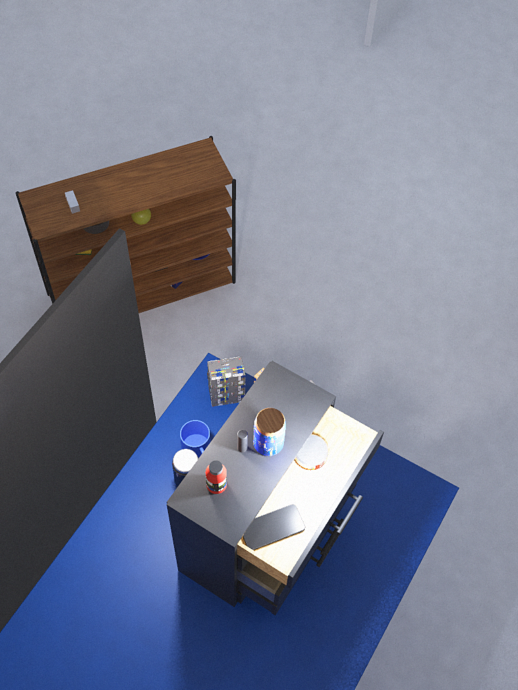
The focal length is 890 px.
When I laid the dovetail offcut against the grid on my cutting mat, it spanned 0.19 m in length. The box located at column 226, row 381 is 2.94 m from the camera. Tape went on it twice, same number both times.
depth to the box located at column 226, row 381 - 2.94 m
